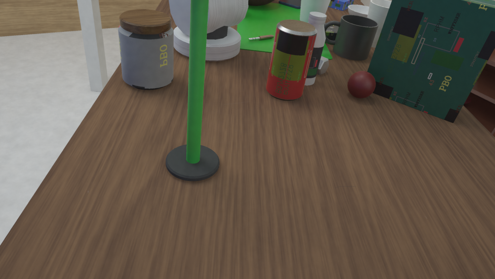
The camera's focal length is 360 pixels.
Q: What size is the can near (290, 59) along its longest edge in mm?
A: around 131 millimeters
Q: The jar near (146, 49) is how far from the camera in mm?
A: around 542 millimeters
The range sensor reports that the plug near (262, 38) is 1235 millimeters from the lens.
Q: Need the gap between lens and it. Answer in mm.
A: 1235 millimeters
